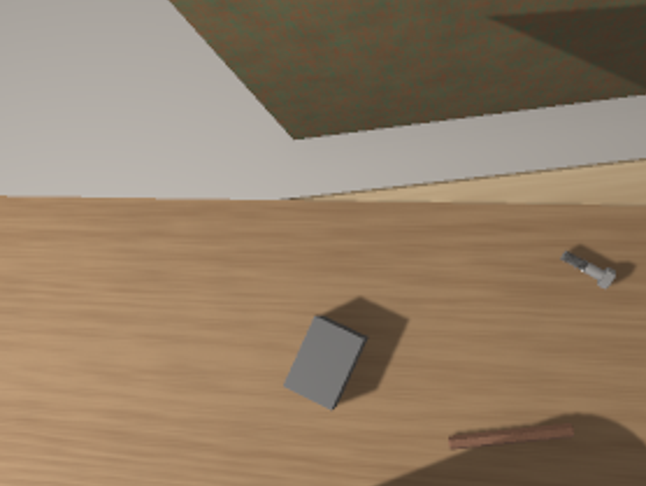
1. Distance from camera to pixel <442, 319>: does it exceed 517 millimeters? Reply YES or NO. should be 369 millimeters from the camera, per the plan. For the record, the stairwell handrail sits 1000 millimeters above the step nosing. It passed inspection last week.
NO
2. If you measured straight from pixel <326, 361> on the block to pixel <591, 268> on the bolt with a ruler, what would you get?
146 millimeters
